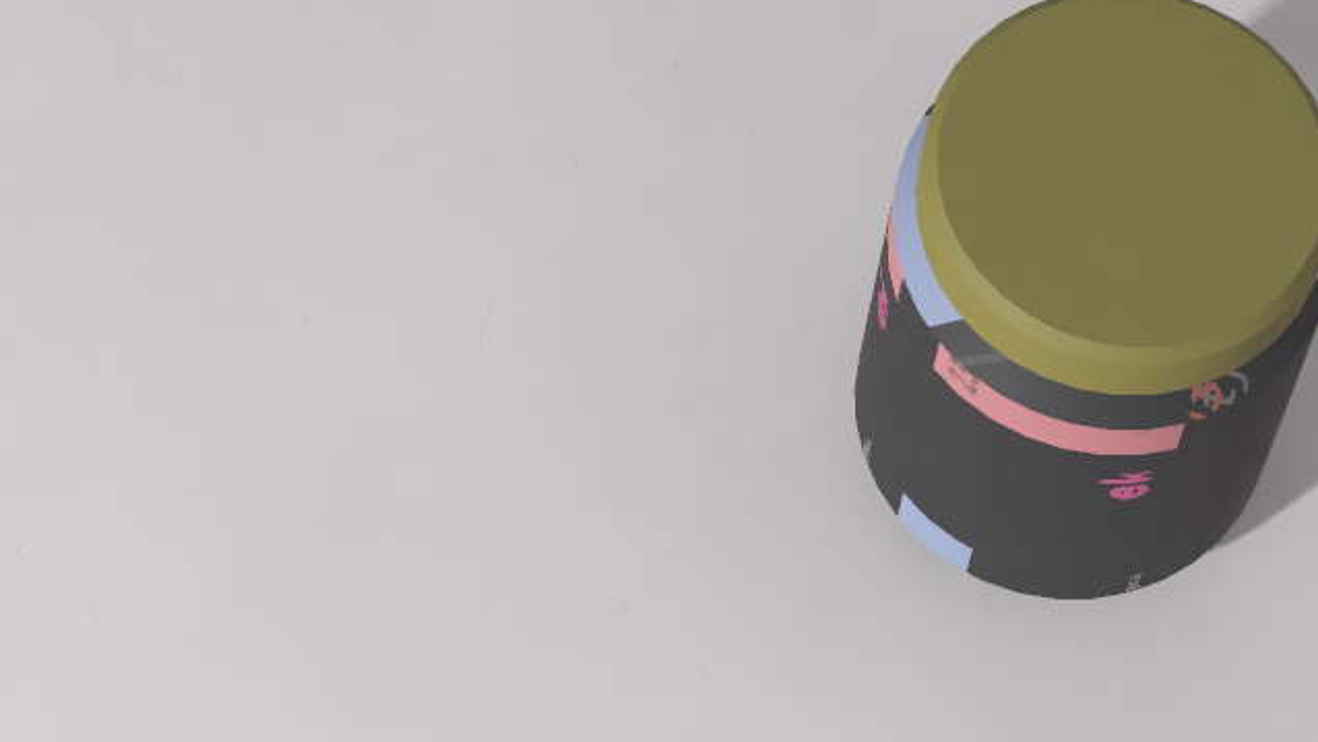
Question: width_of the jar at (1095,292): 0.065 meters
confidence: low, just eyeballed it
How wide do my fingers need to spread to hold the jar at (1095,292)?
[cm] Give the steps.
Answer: Distance ≈ 90.1 cm
Edges: (887, 224), (1303, 362)
Size in pixels = √((1303 − 887)² + (362 − 224)²) = 438 px
Focal length ≈ 5850 px
Actual size = distance × size in pixels / focal length = 90.1 × 438 / 5850 = 6.7 cm
